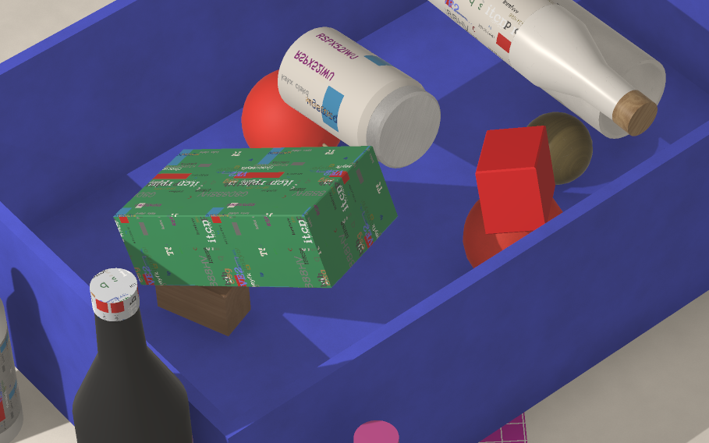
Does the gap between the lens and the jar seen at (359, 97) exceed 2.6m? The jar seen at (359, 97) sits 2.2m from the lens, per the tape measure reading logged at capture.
No
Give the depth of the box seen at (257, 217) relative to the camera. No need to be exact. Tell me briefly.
2.1m from the camera.
